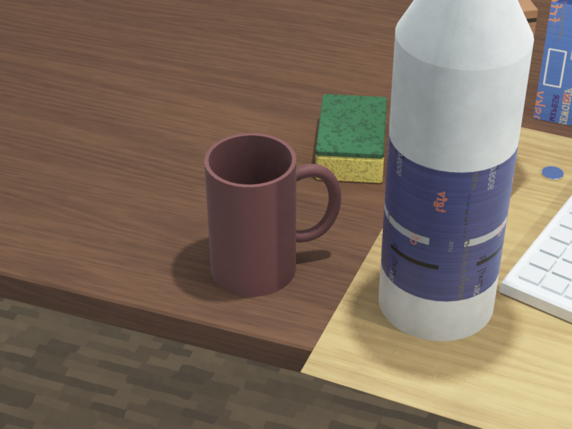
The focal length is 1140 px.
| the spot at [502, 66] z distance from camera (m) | 0.699 |
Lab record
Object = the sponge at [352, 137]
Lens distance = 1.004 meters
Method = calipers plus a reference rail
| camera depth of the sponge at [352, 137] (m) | 1.004 |
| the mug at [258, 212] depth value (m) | 0.841 |
